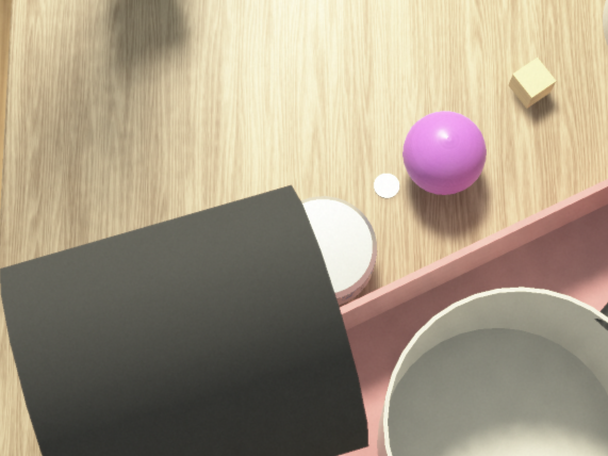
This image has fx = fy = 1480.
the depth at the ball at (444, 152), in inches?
45.5 inches
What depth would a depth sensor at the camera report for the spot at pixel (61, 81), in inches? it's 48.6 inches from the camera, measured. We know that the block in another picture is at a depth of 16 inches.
48.6 inches
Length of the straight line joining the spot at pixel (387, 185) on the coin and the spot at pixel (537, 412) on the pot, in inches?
8.6 inches
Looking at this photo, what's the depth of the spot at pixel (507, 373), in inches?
45.9 inches
